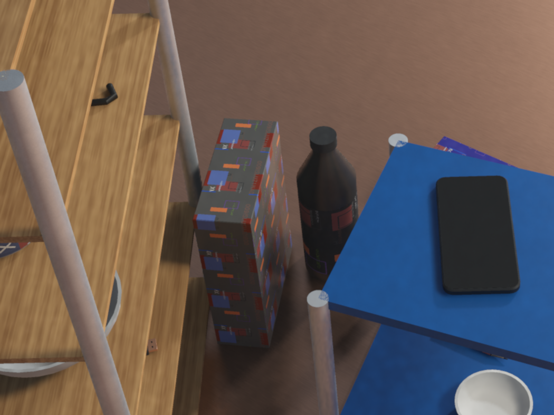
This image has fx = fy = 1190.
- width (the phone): 7.2 cm.
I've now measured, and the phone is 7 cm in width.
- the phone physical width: 7 cm.
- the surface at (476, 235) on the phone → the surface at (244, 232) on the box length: 23.9 cm.
